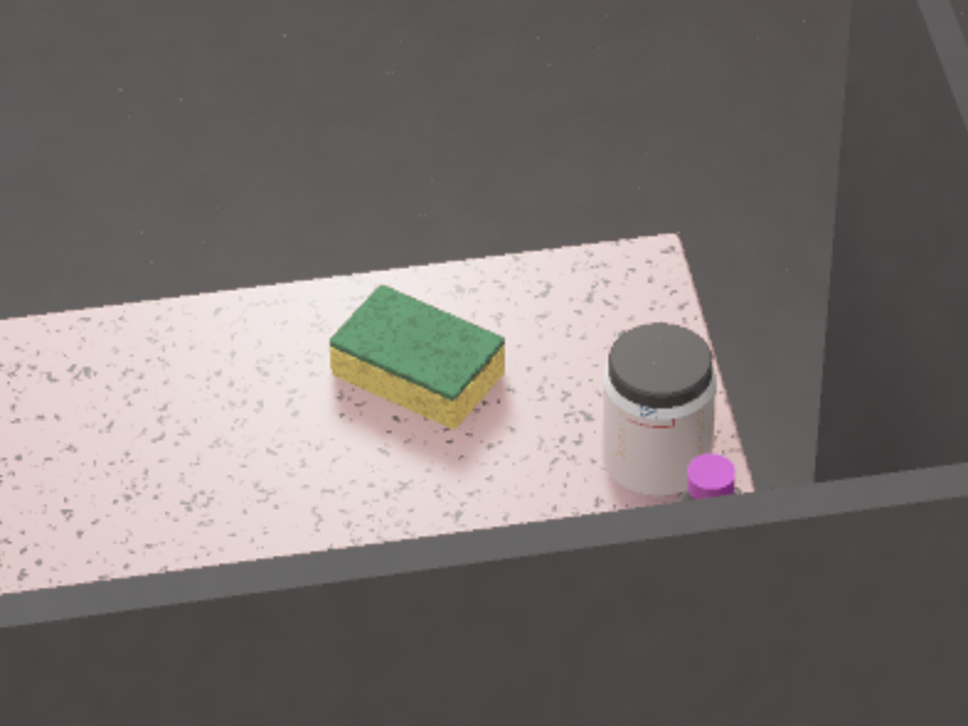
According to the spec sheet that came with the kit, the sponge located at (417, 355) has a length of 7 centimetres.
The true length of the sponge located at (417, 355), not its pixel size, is 7 centimetres.
